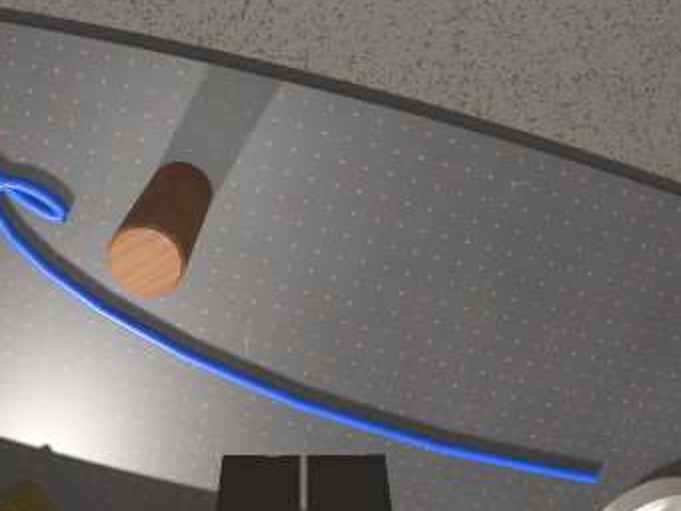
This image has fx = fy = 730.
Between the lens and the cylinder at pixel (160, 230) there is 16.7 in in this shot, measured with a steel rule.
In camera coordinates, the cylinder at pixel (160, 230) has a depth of 16.7 in.
